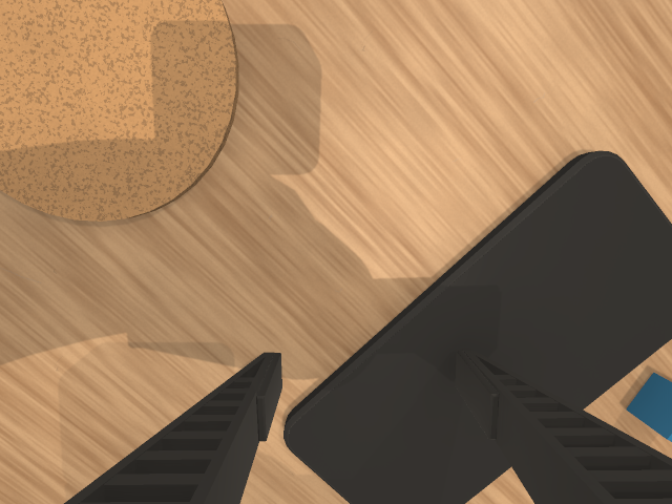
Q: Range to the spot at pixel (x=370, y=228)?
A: 12 centimetres
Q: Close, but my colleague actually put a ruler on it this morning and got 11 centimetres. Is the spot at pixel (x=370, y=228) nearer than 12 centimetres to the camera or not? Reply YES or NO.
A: YES
